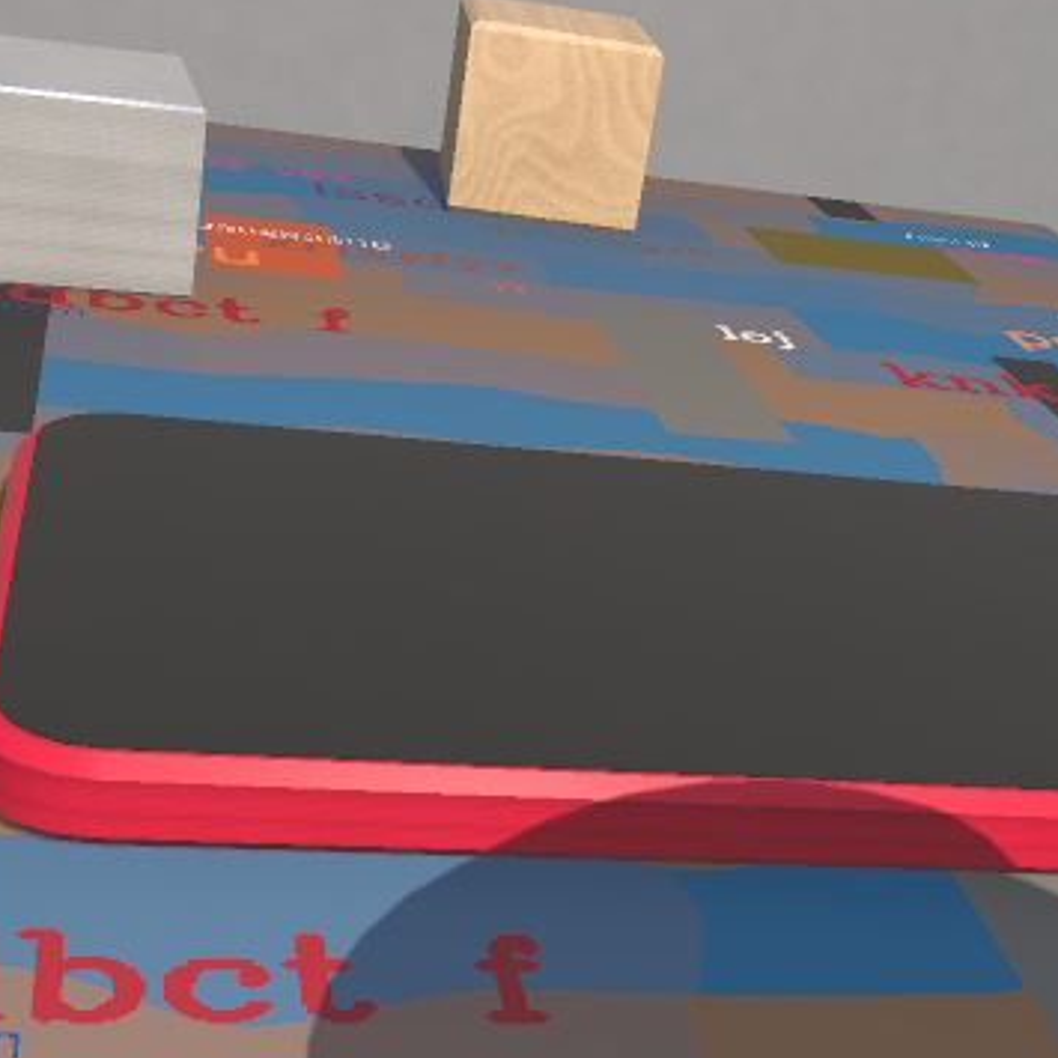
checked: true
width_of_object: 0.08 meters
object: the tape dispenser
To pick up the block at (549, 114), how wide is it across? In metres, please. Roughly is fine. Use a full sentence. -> The true width of the block at (549, 114) is 0.04 meters.
